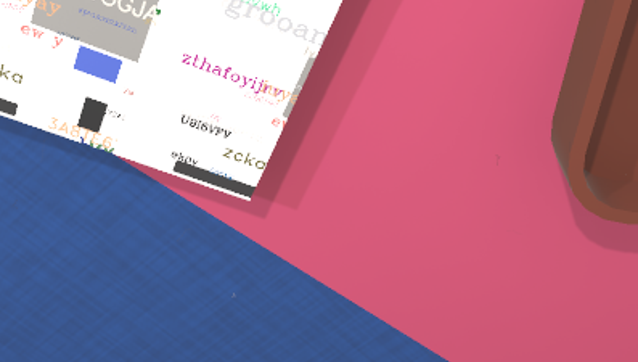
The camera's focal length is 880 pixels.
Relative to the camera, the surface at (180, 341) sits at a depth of 30.7 centimetres.
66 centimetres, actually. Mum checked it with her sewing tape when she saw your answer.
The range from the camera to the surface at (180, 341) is 66 centimetres.
